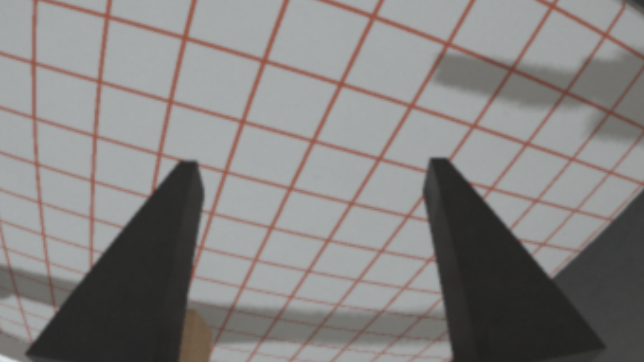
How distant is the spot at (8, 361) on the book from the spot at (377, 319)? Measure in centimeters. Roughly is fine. They're about 36 cm apart.
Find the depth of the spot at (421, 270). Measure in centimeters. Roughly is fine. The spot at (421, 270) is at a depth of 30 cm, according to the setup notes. The stated value is 30 cm.
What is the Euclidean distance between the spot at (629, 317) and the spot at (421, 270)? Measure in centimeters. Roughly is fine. It comes to 211 cm.
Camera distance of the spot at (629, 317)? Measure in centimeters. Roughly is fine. Depth: 184 cm.
